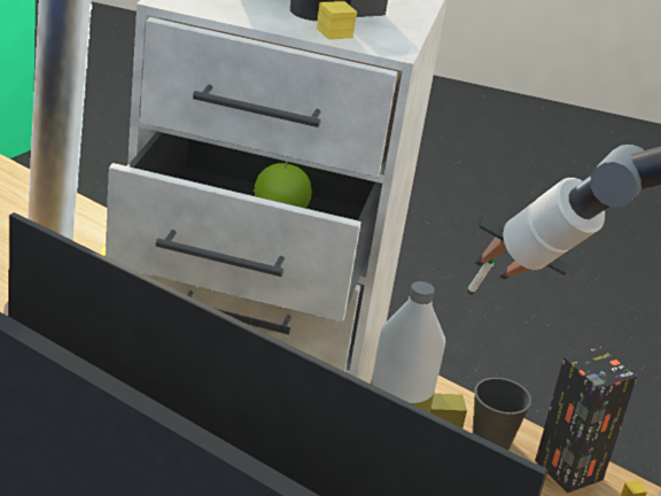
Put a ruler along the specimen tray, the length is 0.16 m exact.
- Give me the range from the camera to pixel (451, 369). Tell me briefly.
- Close to 3.13 m.
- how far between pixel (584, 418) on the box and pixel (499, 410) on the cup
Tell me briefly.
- My estimate is 0.18 m.
